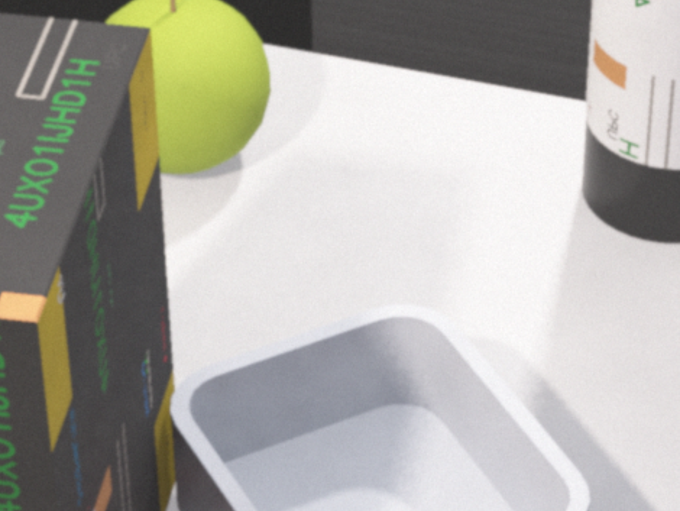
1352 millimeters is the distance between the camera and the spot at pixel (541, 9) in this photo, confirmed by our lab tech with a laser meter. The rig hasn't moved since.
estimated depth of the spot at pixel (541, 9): 1352 millimeters
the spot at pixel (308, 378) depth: 921 millimeters
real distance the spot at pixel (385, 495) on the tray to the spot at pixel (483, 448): 36 millimeters
